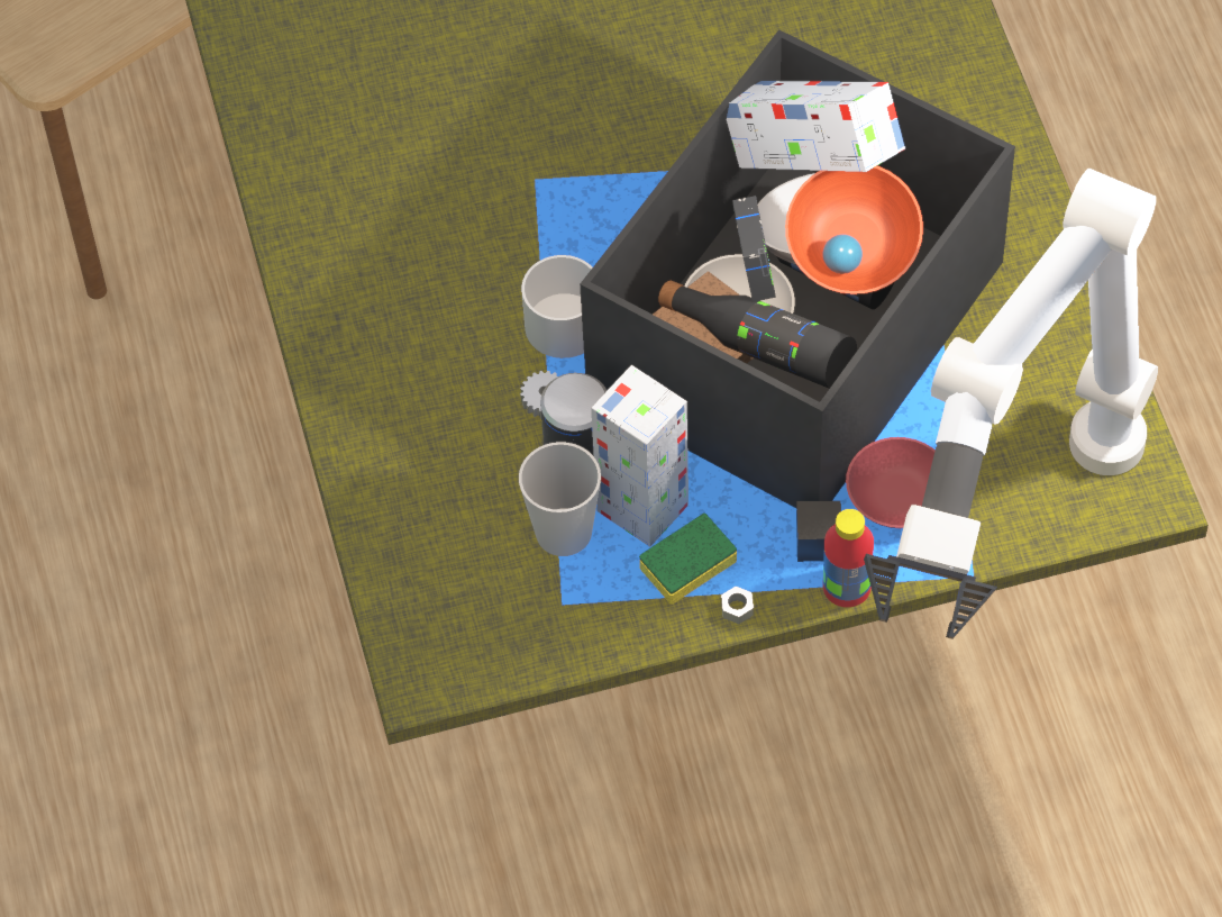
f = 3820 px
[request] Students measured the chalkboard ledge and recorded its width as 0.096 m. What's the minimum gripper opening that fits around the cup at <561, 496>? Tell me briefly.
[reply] In reality, the cup at <561, 496> is 0.08 m wide.
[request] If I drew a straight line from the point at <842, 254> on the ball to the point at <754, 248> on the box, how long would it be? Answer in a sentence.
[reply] The 3D distance between the point at <842, 254> on the ball and the point at <754, 248> on the box comes to 0.1 m.
